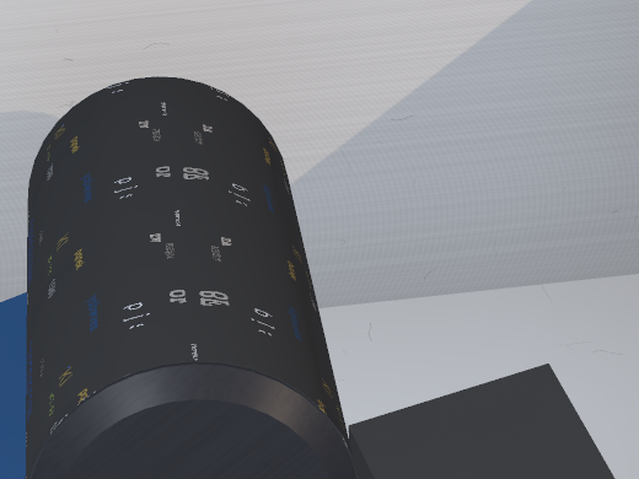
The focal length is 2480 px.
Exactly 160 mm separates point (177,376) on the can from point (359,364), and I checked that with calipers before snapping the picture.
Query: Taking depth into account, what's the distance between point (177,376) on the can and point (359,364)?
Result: 160 mm
